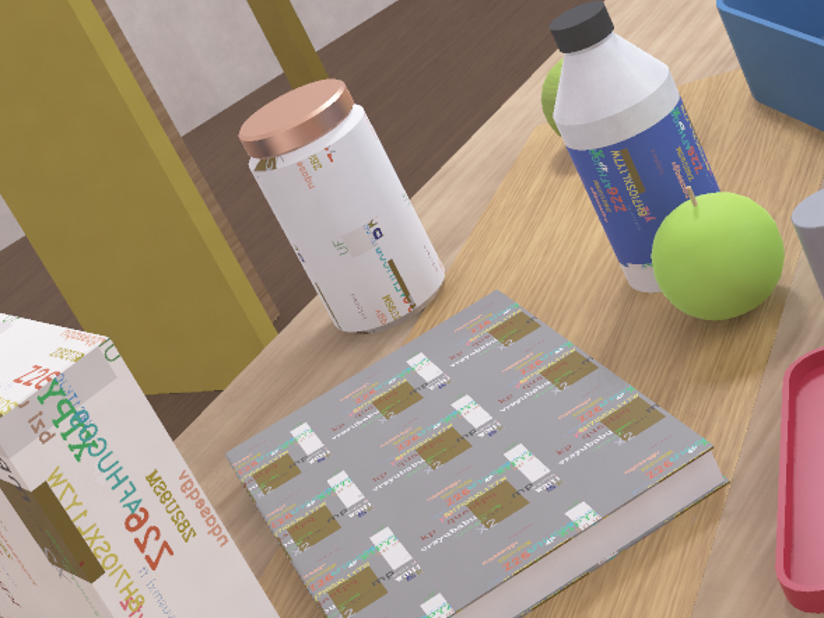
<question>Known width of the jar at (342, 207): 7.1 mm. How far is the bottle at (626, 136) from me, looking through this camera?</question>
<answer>About 85 centimetres.</answer>
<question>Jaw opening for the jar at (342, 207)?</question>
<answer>It looks closer to 7.1 centimetres, so I'd double-check that 7.1 mm.</answer>
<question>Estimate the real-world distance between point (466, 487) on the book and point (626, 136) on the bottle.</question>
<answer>About 20 centimetres.</answer>
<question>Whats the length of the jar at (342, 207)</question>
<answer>About 14.7 centimetres.</answer>
